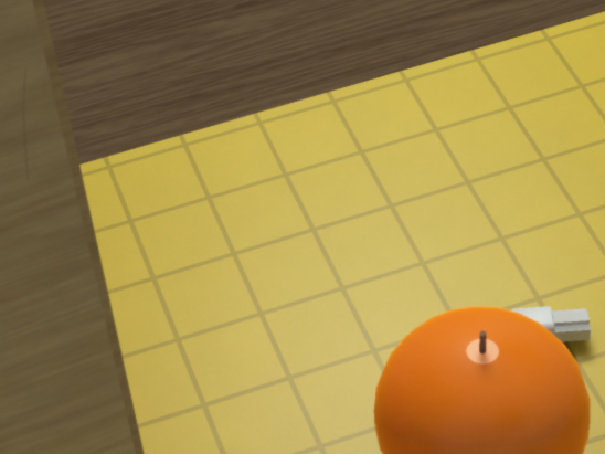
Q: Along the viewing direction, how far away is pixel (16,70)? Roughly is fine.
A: 0.4 m
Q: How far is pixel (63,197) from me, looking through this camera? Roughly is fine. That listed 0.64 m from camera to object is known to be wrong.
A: 0.44 m
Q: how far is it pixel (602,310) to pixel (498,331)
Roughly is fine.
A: 0.11 m
